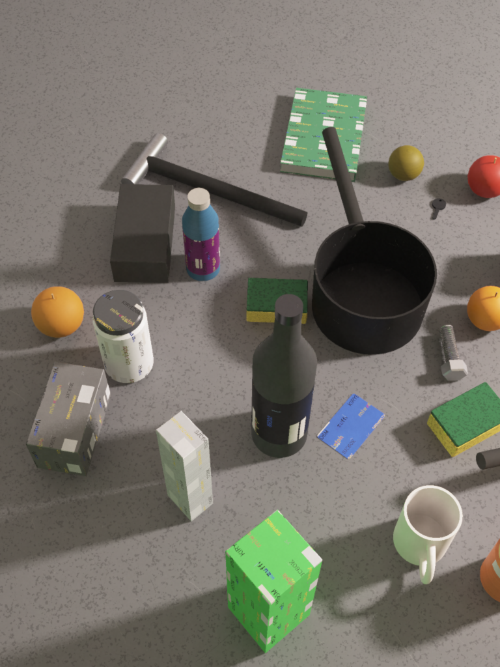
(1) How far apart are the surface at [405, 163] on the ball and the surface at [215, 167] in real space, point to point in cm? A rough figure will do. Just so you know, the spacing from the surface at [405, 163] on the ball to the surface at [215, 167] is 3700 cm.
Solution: 3700 cm can't be right. It looks like about 31 cm.
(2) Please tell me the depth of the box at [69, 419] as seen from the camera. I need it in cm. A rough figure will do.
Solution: 113 cm.
